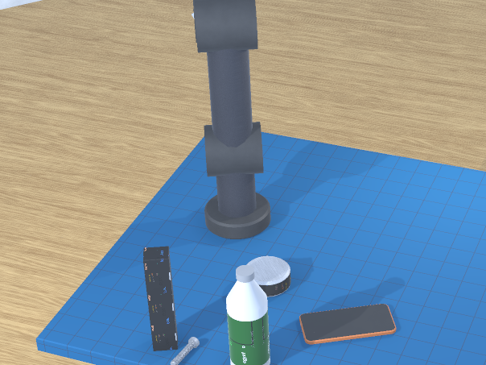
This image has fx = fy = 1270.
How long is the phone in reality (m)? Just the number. 0.16
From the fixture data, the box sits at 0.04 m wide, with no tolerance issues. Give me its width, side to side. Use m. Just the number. 0.04
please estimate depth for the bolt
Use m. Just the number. 2.01
